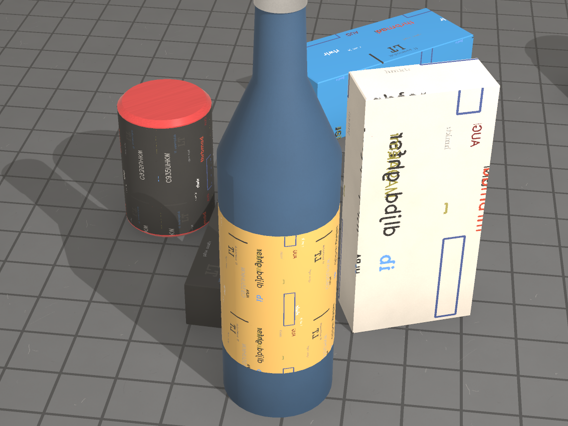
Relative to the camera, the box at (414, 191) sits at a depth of 78.3 centimetres.
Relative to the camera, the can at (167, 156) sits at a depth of 89.2 centimetres.
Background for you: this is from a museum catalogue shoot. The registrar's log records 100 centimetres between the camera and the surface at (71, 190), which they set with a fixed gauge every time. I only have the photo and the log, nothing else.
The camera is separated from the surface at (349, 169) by 79.6 centimetres.
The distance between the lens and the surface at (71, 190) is 100 centimetres.
